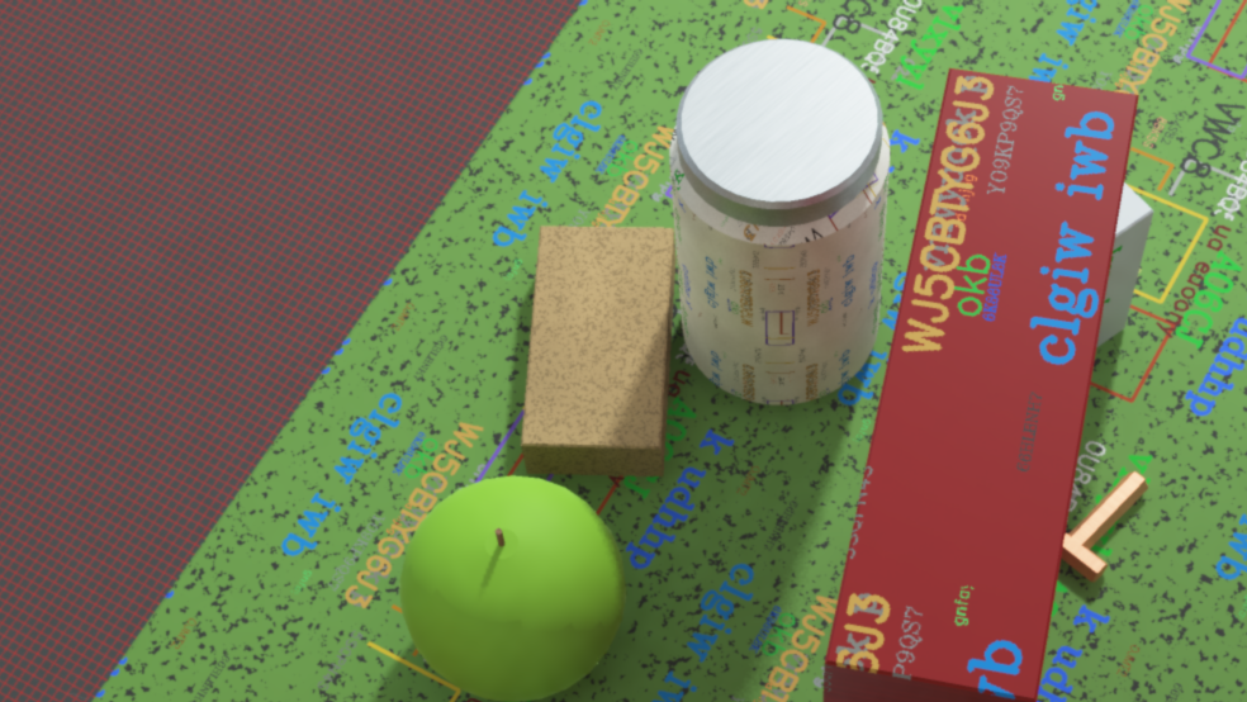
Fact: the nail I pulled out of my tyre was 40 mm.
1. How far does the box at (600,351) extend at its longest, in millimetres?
105 mm
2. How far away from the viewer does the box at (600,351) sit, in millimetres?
936 mm
